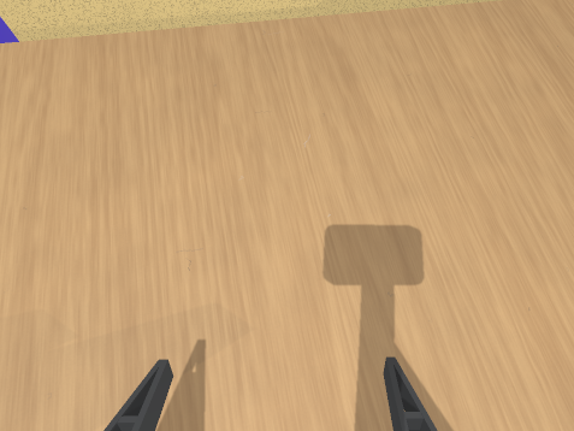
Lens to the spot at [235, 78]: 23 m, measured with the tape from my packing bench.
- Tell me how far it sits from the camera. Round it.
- That 23 m doesn't fit this picture. I'd estimate 23cm.
